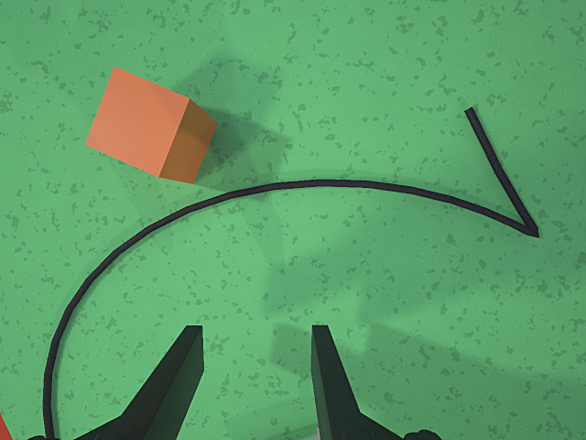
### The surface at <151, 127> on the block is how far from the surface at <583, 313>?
199 mm

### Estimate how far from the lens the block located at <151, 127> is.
106 mm

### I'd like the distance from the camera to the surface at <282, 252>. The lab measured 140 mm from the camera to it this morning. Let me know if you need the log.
140 mm

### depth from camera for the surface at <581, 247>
131 mm

